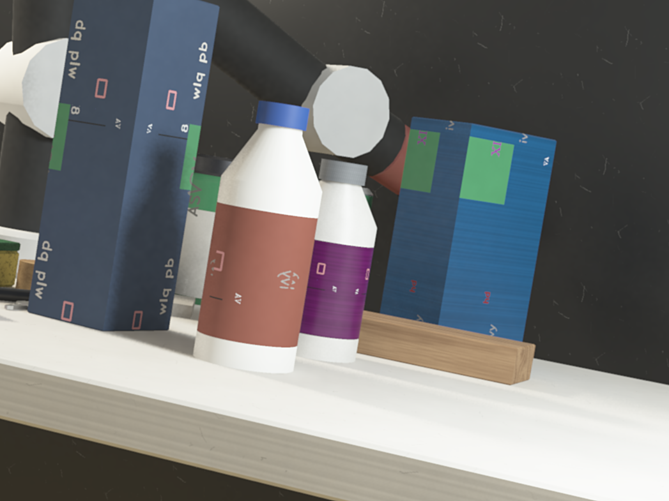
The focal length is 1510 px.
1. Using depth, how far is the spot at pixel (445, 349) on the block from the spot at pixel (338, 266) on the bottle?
I'd say 4 in.
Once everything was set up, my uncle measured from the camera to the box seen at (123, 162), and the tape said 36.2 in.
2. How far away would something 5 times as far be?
That comes to 181 in.
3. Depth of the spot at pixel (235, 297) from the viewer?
The depth is 33.8 in.
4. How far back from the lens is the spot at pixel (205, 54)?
Depth: 38 in.
